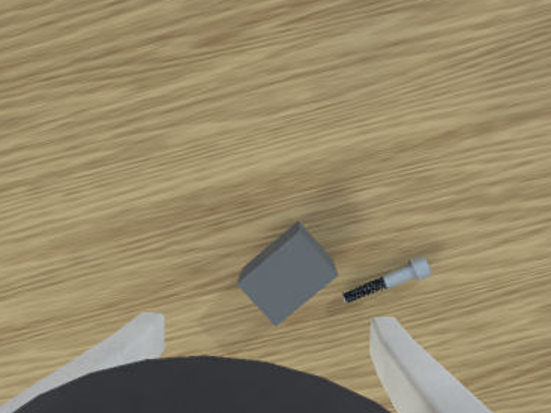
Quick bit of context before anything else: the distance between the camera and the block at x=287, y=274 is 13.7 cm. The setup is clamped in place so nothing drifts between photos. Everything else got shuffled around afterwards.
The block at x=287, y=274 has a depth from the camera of 13.7 cm.
